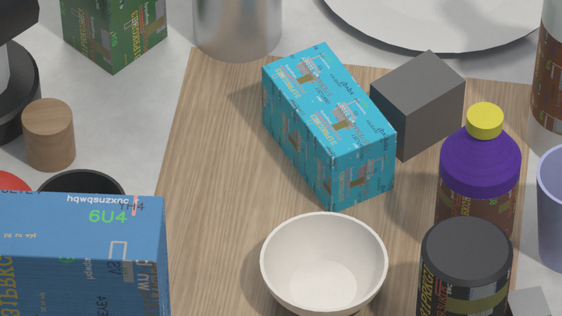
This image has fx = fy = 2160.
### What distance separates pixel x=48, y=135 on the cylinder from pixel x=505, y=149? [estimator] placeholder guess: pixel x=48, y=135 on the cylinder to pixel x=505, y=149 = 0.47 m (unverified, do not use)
approx. 0.41 m

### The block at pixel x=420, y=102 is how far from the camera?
approx. 1.9 m

